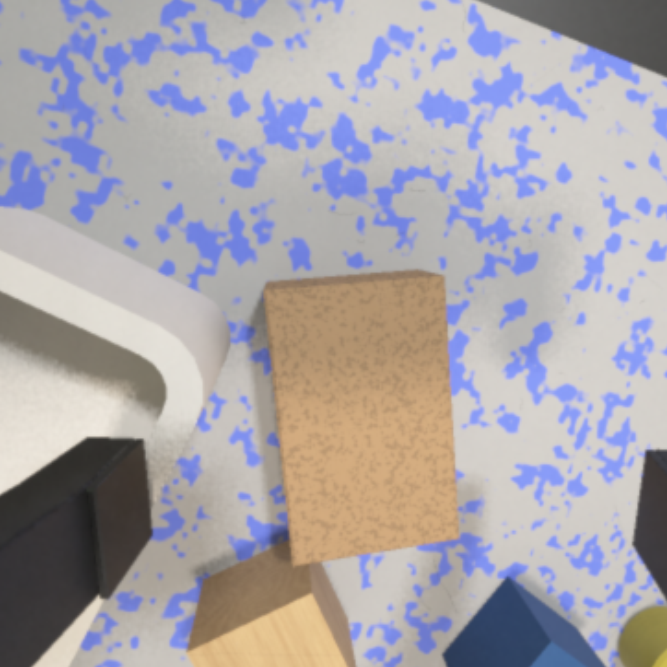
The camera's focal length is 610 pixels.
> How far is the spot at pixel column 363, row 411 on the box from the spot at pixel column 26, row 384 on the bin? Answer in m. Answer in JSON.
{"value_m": 0.095}
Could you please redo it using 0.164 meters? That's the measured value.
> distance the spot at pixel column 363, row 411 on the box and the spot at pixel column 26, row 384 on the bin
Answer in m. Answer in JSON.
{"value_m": 0.164}
